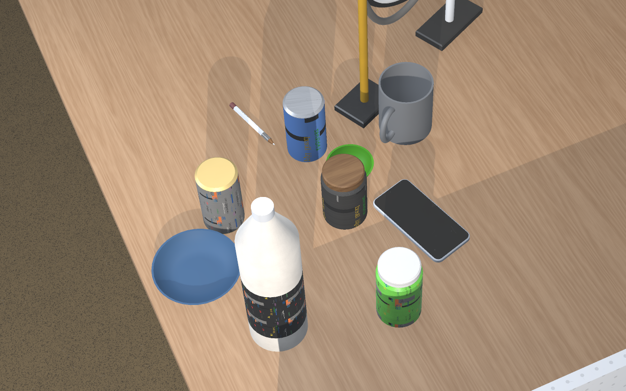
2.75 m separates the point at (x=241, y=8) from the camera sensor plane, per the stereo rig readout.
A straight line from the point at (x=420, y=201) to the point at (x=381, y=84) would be 0.24 m long.
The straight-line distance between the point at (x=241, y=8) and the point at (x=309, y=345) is 0.85 m.
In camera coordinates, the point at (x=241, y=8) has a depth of 2.75 m.
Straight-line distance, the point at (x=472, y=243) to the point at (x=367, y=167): 0.26 m.
